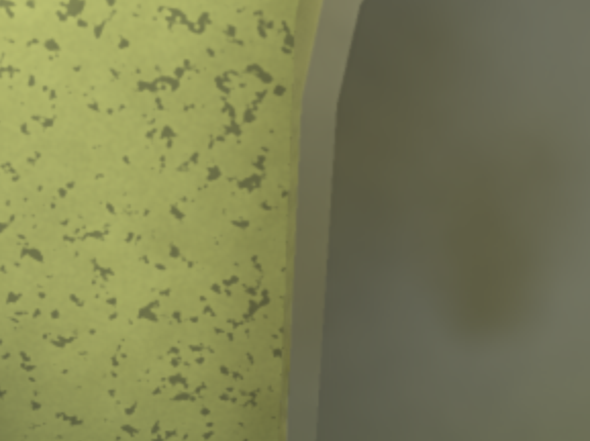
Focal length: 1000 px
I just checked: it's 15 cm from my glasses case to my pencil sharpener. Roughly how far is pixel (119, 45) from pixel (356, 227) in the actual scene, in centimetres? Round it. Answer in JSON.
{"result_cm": 3}
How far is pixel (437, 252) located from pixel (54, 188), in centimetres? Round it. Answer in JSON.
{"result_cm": 4}
